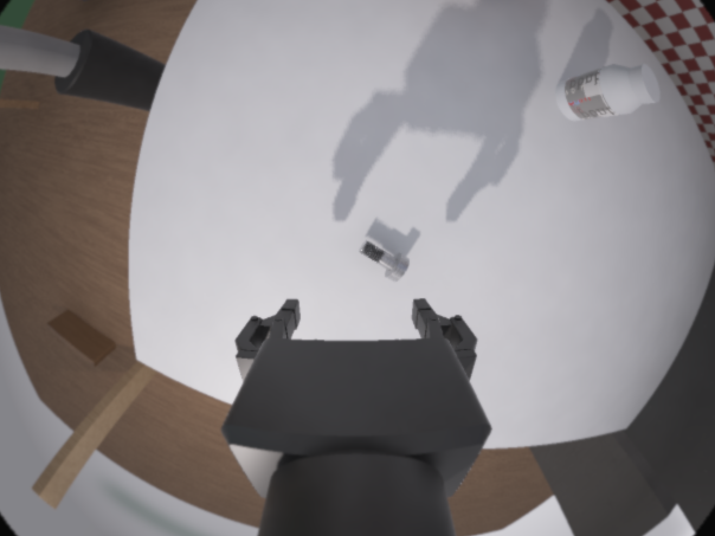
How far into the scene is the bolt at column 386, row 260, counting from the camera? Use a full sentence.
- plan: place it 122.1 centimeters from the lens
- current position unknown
The bolt at column 386, row 260 is at a depth of 20.4 centimeters.
